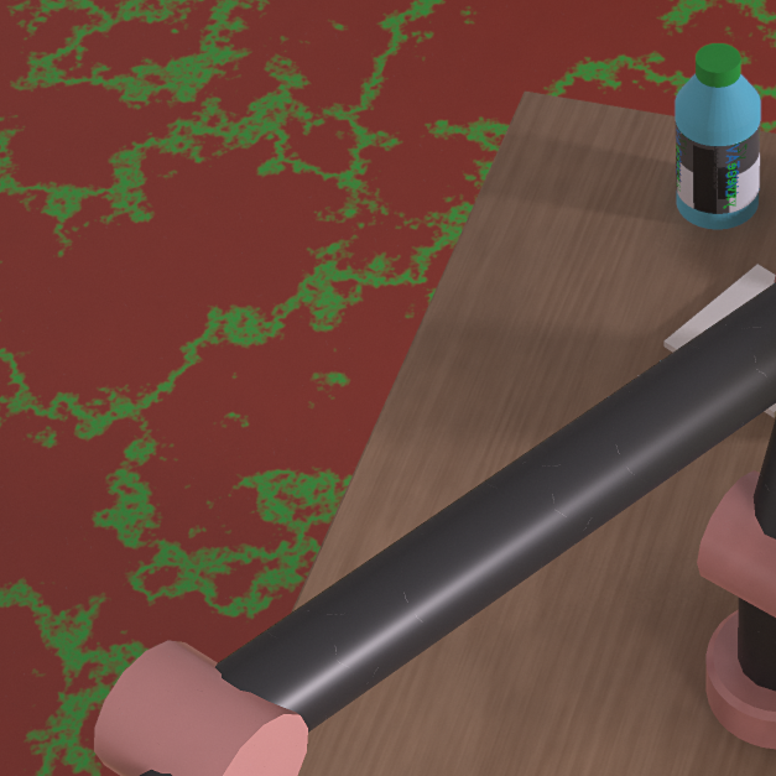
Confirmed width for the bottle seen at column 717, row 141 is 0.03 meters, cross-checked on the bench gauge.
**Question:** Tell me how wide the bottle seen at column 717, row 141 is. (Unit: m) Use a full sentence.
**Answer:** Measured across, the bottle seen at column 717, row 141 comes to 0.03 meters.

